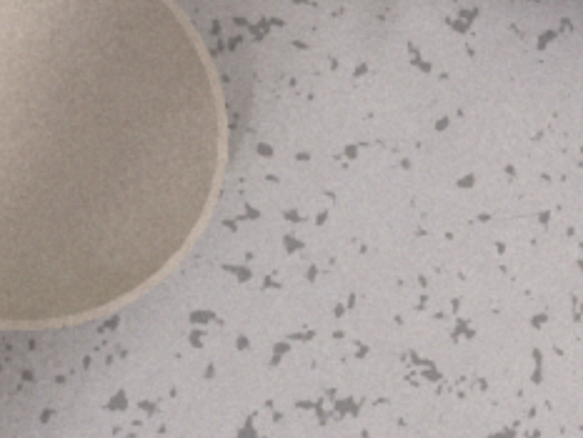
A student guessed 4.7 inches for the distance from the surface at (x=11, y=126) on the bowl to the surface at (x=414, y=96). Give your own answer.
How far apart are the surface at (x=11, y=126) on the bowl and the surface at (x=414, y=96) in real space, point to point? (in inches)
roughly 5.4 inches

